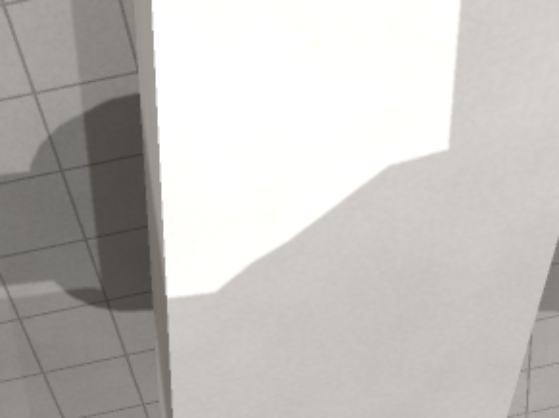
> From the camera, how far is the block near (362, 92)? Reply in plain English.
Maybe 10.9cm.
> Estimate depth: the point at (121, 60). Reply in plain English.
It's about 15cm away.
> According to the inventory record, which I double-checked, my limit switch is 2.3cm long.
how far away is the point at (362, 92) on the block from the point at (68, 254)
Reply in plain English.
Approximately 7.9cm.
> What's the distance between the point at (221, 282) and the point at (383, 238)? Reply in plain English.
The distance is about 1.9cm.
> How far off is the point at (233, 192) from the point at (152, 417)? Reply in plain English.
I get 10.1cm.
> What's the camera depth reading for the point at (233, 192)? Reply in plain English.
The camera is 11.5cm from the point at (233, 192).
